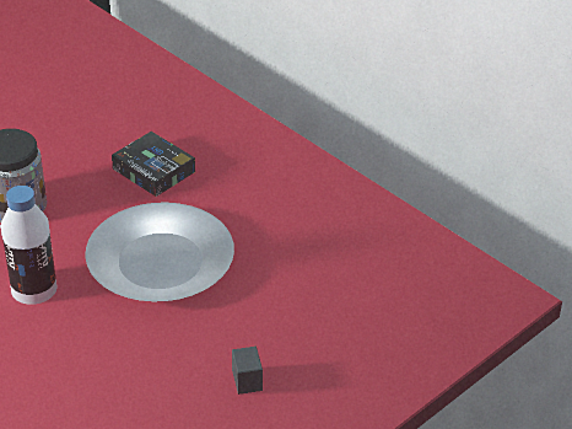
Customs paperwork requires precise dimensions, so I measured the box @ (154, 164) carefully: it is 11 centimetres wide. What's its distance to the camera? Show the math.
Physical span = 11.0 cm (given)
Endpoints: (127, 146), (180, 180)
Span in the image = √((180 - 127)² + (180 - 146)²) = 63 px
Focal length ≈ 1400 px
Depth = focal length × physical span / span in the image = 1400 × 11.0 / 63 = 244.4 cm
